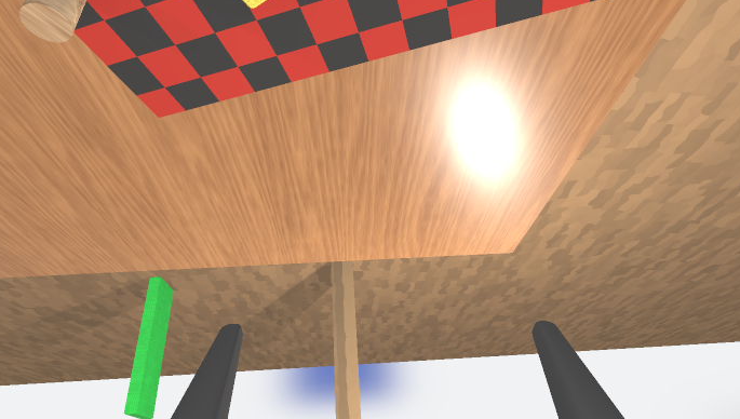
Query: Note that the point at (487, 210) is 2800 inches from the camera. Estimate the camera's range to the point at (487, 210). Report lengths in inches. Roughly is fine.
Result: 2800 inches can't be right. It looks like about 27 inches.
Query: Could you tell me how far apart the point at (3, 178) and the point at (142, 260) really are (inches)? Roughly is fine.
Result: Approx. 10 inches.
